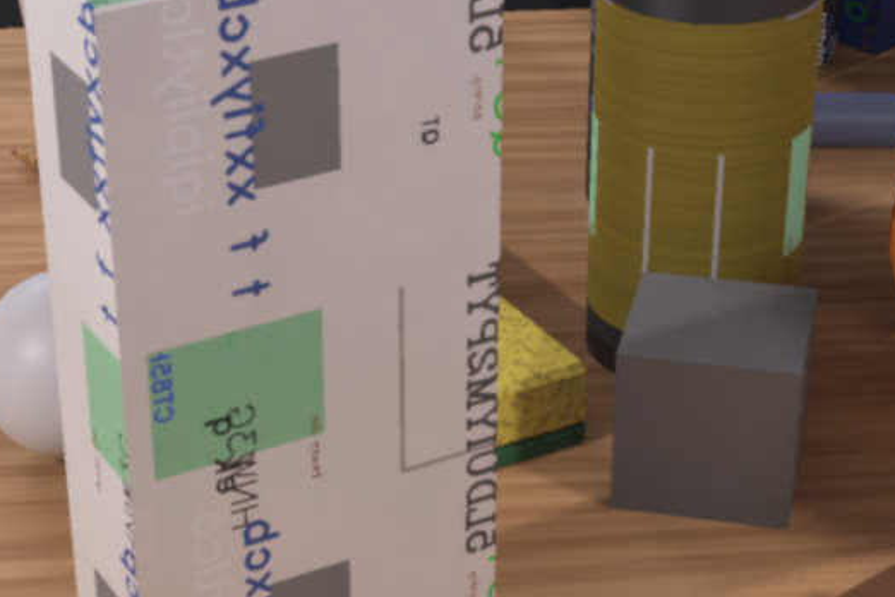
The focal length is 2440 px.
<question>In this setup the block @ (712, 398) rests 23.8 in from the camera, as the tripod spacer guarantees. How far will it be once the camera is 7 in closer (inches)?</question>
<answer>Going by the figure you gave, it's 16.8 in.</answer>
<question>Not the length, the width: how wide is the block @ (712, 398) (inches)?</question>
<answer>1.9 in wide.</answer>
